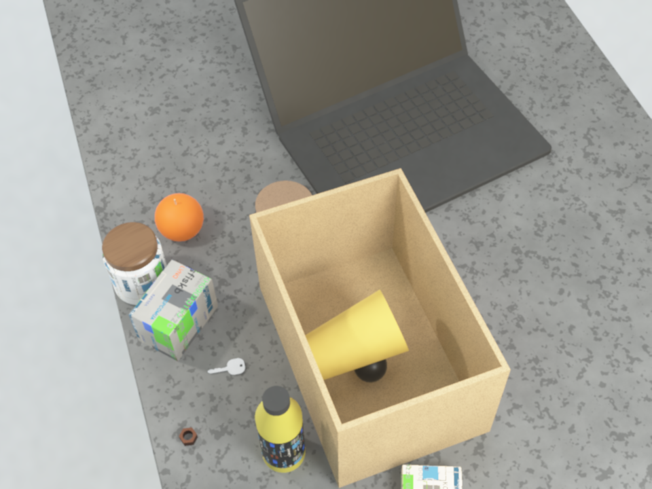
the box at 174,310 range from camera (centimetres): 115
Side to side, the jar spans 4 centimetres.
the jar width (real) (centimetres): 4
